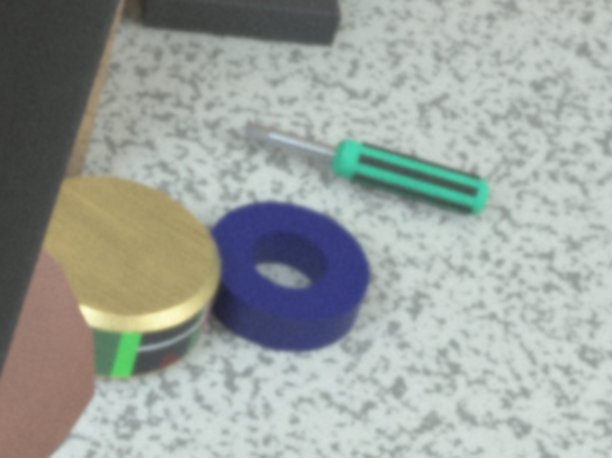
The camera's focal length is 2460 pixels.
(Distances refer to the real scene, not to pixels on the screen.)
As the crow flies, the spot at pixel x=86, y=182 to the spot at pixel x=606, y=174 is 26.2 cm.
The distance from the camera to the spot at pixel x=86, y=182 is 97.6 cm.
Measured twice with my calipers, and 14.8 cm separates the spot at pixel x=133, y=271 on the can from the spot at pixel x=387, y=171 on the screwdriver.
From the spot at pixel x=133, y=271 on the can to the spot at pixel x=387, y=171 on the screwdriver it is 14.8 cm.
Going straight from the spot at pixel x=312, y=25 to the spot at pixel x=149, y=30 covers 7.1 cm.
